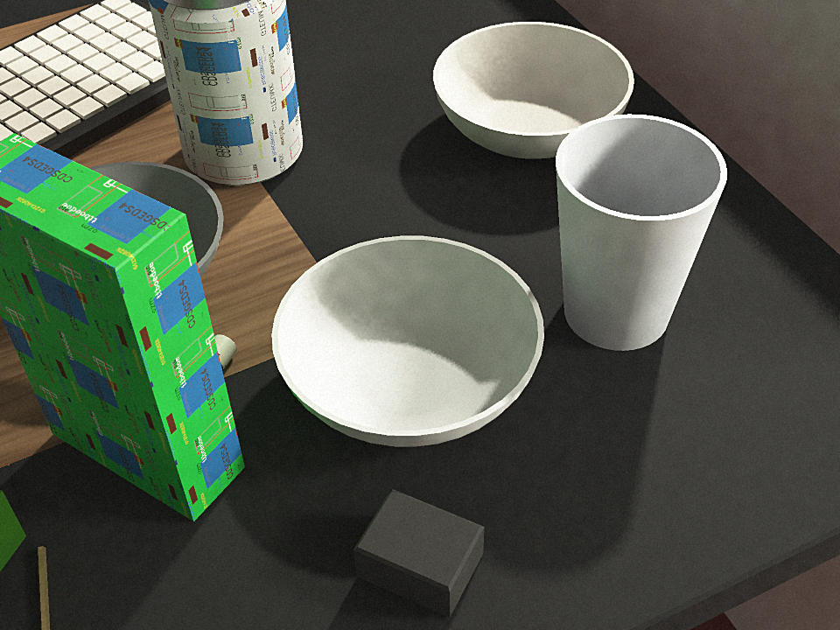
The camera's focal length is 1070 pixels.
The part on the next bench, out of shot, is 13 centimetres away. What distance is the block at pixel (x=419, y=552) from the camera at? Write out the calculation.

Real span ≈ 5.1 cm
Endpoints: (366, 527), (472, 574)
Span in pixels = √((472 - 366)² + (574 - 527)²) = 116 px
Distance from the camera = focal length · real span / span in pixels = 1070 · 5.1 / 116 = 47.0 cm
